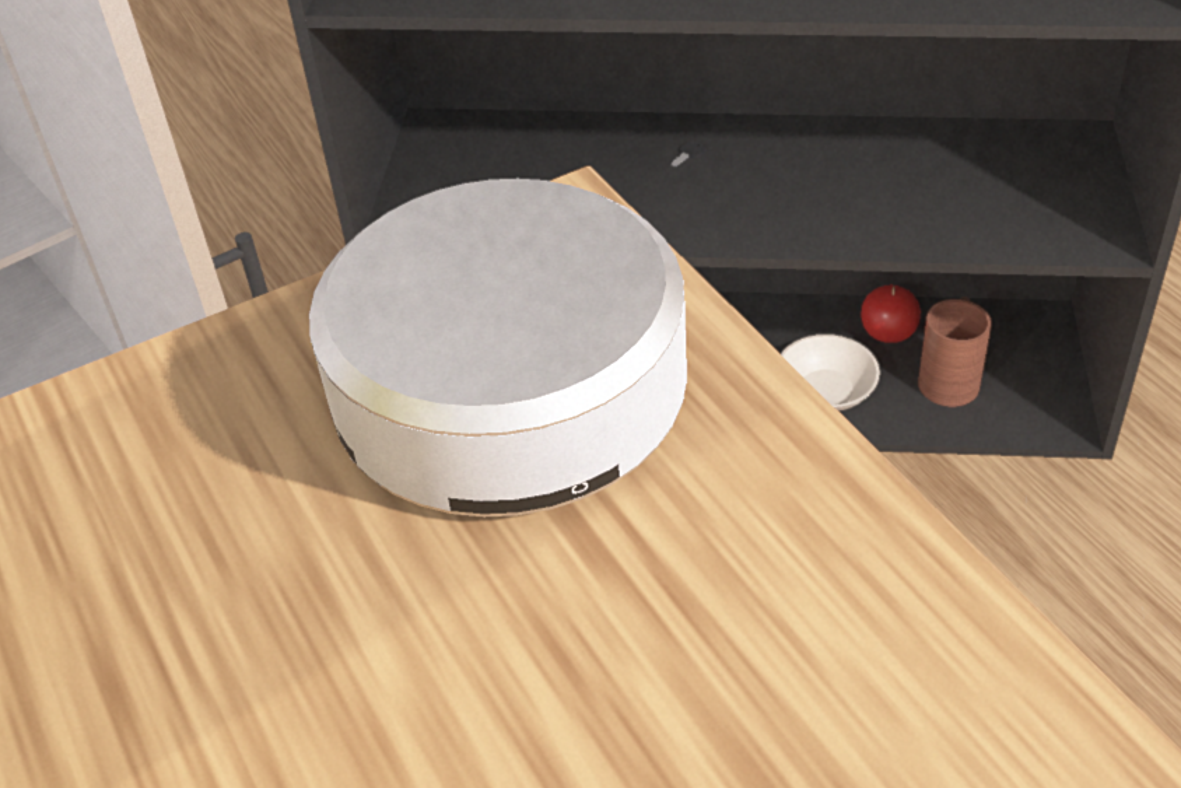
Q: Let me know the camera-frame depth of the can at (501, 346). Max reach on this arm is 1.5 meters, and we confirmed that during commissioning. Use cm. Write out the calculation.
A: Actual size ~ 8.1 cm
Edges: (314, 352), (685, 343)
Apparent size = sqrt((685 - 314)**2 + (352 - 343)**2) = 371 px
Focal length ~ 1410 px
Depth = focal length * actual size / apparent size = 1410 * 8.1 / 371 = 30.8 cm
